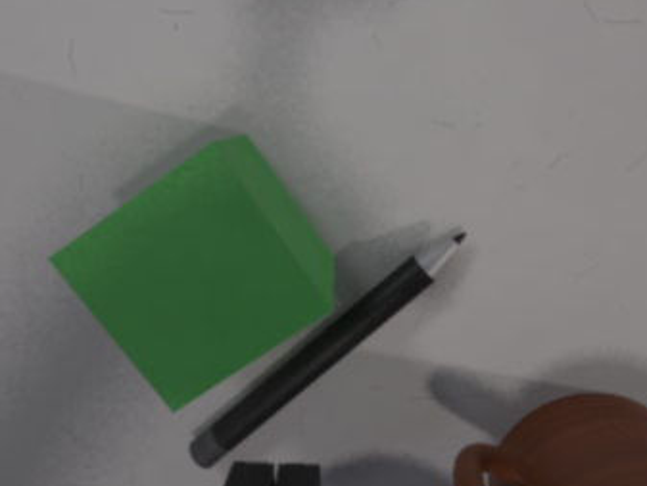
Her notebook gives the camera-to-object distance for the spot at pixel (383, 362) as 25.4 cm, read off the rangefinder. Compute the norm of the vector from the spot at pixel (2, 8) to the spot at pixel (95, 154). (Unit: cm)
Straight line: 6.7 cm.
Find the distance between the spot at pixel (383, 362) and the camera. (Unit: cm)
No need to estimate: it's 25.4 cm.
